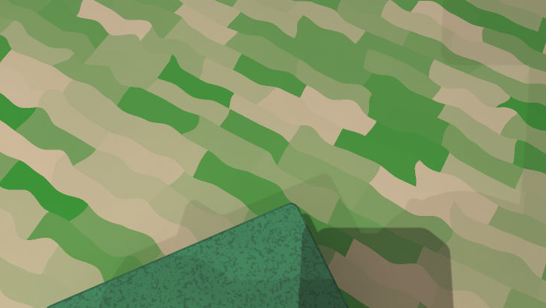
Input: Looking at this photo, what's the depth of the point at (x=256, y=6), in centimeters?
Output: About 26.3 cm.
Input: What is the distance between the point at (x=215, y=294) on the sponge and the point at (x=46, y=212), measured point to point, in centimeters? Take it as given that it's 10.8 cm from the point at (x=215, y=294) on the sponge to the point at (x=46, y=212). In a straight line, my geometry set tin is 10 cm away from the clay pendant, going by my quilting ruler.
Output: 10.8 cm.
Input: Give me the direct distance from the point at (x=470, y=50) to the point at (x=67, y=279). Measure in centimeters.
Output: About 25.7 cm.
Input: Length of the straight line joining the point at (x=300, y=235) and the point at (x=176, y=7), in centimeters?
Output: About 17.4 cm.
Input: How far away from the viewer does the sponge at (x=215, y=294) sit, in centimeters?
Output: About 15.2 cm.
